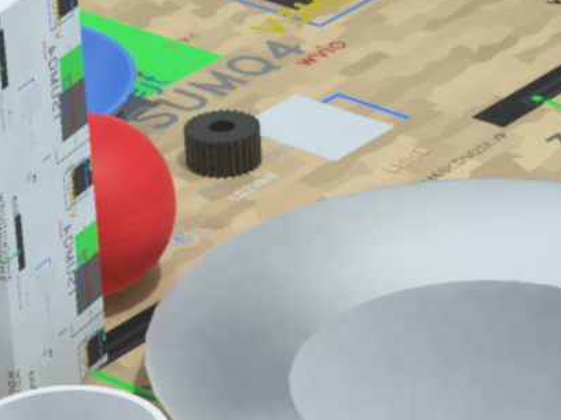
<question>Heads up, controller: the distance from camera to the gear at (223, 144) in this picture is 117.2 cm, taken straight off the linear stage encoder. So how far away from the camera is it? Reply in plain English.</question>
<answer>The distance from the camera to the gear at (223, 144) is 117.2 cm.</answer>
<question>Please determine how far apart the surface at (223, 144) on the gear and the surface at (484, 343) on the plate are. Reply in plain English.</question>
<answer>Measured point to point, the surface at (223, 144) on the gear and the surface at (484, 343) on the plate are 15.6 cm apart.</answer>
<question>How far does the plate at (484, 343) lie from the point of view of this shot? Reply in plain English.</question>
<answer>The plate at (484, 343) sits 106 cm from the camera.</answer>
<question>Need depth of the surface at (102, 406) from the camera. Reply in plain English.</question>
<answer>The distance from the camera to the surface at (102, 406) is 91.1 cm.</answer>
